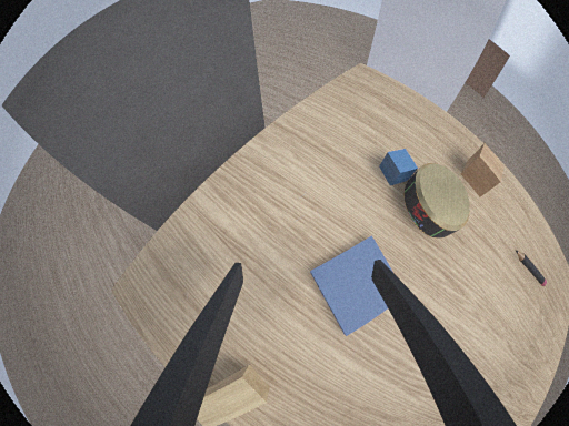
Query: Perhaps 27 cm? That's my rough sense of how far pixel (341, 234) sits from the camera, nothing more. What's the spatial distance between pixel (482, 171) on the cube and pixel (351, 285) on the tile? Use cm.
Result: Around 25cm.
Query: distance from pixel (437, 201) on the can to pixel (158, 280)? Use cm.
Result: About 30.4cm apart.
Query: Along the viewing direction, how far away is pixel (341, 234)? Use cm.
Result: Pixel (341, 234) sits about 19.9cm away.
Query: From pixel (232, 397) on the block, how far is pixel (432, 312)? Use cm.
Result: 20.9cm or so.
